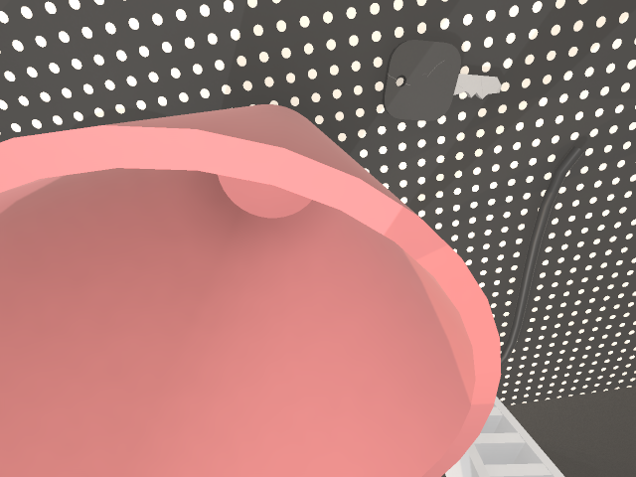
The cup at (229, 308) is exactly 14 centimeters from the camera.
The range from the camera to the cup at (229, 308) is 14 centimeters.
